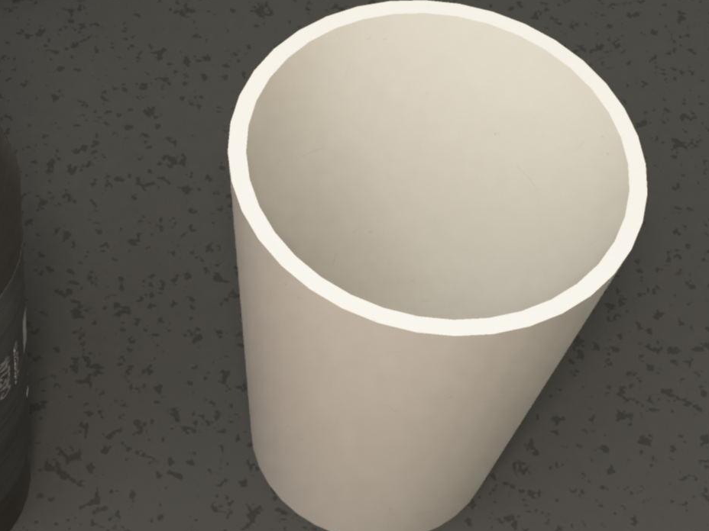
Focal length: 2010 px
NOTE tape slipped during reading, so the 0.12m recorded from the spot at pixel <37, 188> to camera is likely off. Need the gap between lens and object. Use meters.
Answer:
0.439 meters.
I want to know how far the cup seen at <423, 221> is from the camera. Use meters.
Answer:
0.396 meters.
